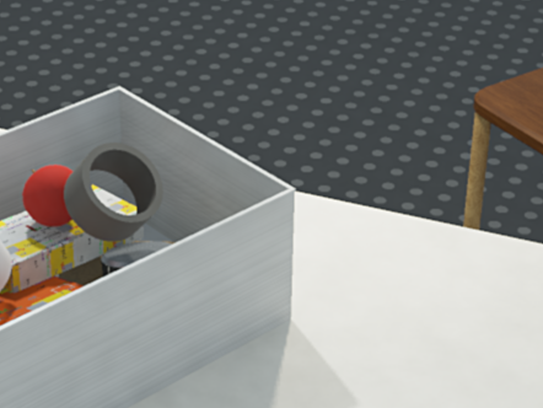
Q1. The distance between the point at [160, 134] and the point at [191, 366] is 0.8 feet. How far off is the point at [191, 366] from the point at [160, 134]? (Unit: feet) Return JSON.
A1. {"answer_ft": 0.8}

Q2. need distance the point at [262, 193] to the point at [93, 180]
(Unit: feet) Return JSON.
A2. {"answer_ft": 0.7}

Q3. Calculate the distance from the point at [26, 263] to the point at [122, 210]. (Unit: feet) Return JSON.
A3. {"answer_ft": 0.4}

